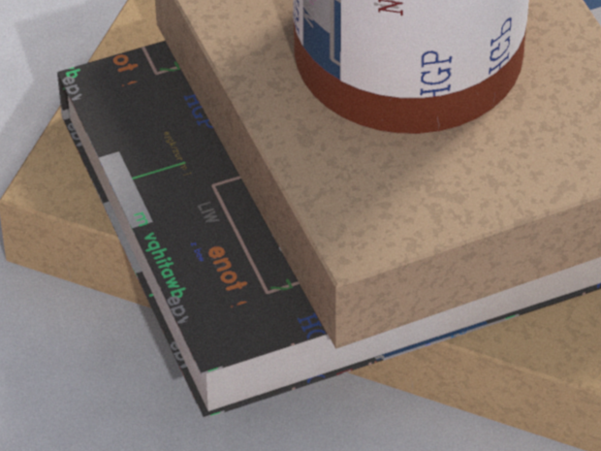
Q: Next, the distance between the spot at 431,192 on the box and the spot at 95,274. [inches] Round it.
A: roughly 5 inches
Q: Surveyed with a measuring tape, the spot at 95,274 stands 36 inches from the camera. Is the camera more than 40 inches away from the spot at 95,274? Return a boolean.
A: false
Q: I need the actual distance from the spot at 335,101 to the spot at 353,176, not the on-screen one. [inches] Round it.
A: roughly 1 inch
